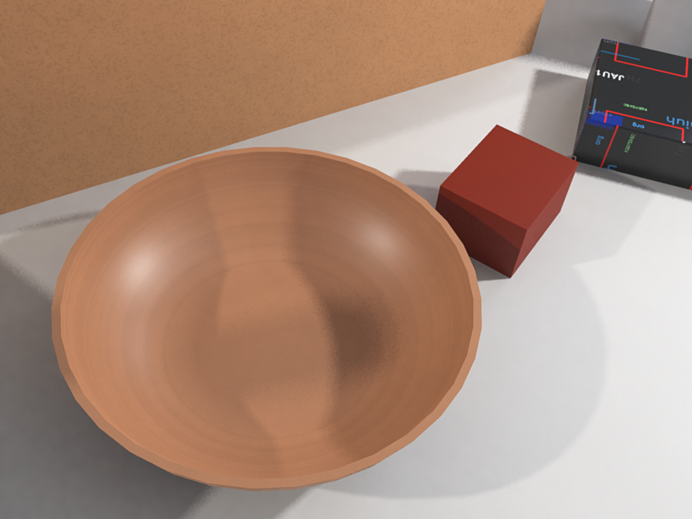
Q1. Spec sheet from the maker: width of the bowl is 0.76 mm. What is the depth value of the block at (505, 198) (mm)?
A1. It's about 337 mm away.

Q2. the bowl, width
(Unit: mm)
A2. 0.76 mm can't be right. It looks like about 150 mm.

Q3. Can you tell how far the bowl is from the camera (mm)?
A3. Roughly 322 mm.

